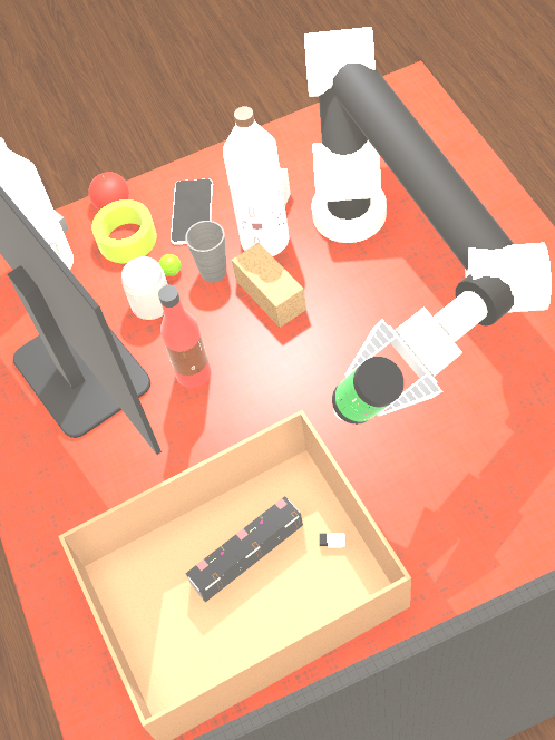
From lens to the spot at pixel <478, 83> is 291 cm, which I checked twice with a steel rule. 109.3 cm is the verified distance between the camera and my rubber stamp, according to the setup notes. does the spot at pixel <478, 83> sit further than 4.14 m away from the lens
No.
